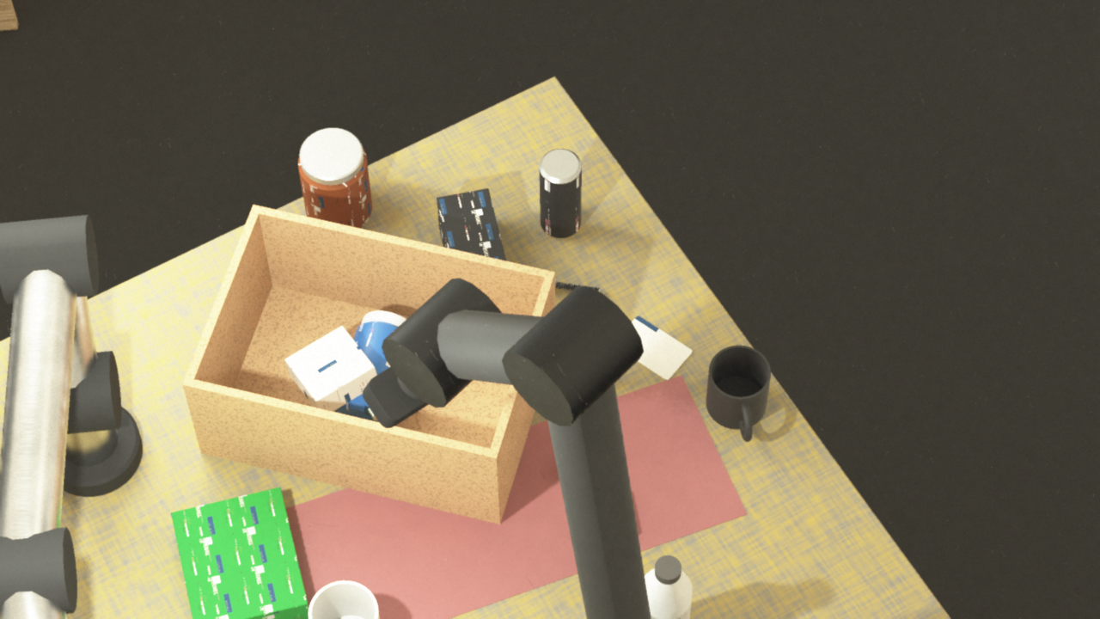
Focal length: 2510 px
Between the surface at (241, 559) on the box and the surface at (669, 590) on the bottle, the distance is 0.52 m.
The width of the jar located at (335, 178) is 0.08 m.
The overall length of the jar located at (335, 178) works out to 0.12 m.
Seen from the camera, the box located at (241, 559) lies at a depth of 2.82 m.
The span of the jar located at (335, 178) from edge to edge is 0.08 m.
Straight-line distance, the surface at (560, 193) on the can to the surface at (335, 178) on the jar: 0.27 m.
